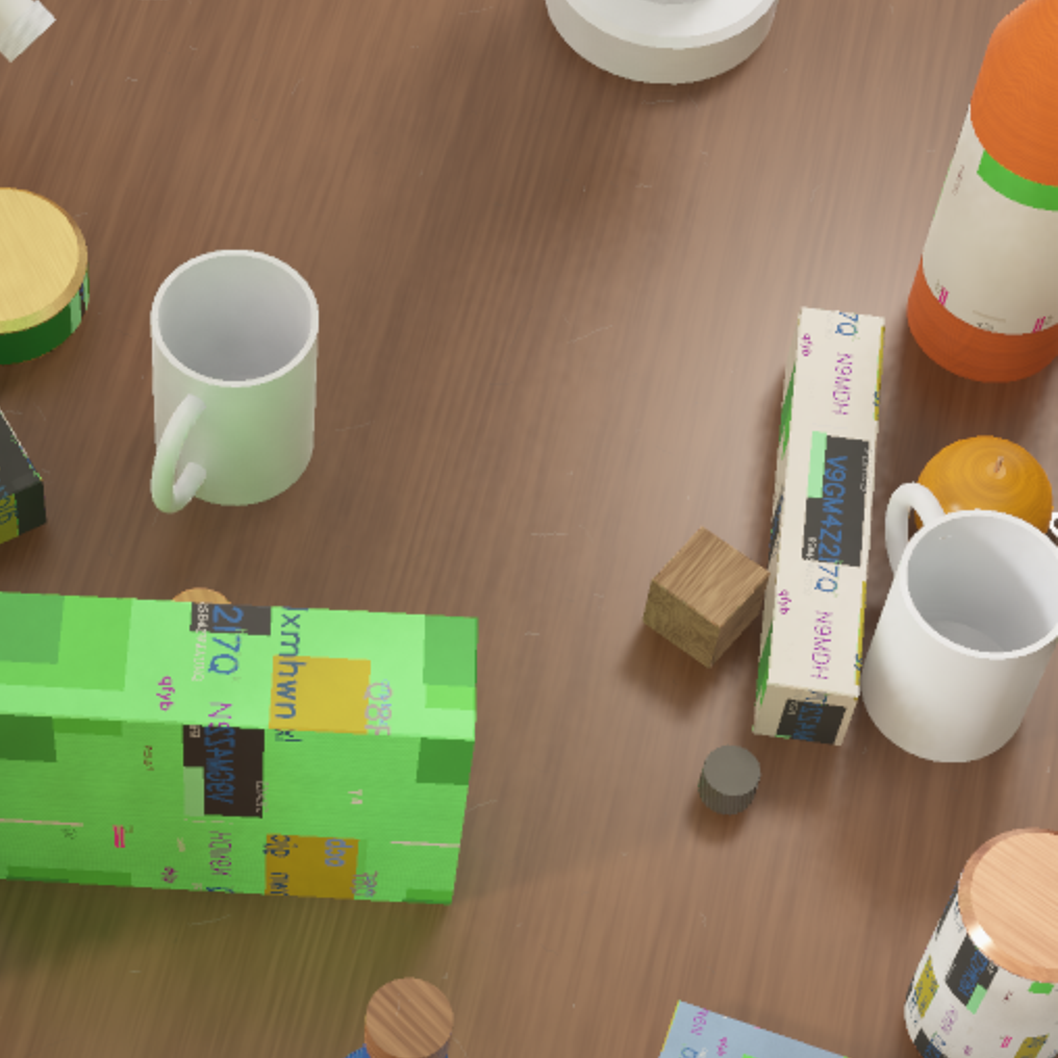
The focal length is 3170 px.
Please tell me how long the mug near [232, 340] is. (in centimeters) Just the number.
12

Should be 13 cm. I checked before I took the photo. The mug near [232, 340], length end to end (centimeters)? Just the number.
13

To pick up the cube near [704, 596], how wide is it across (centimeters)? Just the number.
5

